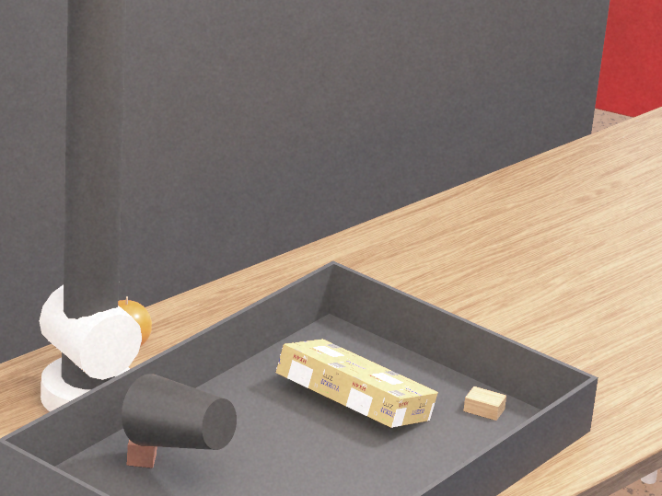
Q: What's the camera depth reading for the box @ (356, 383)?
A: 306 cm
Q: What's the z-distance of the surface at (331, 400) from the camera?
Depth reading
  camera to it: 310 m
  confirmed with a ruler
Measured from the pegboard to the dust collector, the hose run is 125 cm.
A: About 313 cm, going by the photo. Is 310 m a typo?
